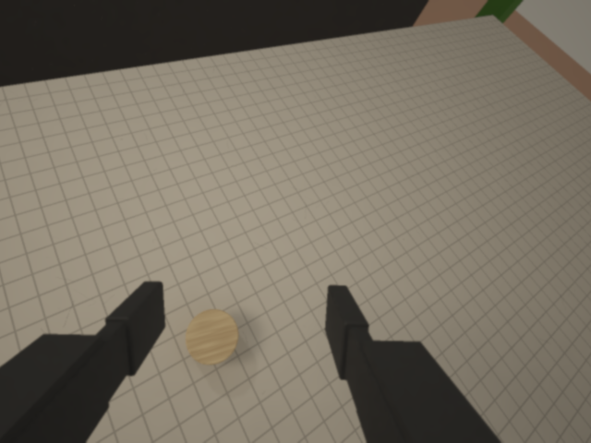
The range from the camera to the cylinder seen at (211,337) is 0.22 m.
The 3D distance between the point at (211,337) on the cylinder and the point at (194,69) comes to 0.338 m.
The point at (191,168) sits 0.31 m from the camera.
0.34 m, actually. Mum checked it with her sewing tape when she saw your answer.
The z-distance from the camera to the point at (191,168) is 0.34 m.
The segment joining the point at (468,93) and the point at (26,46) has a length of 0.793 m.
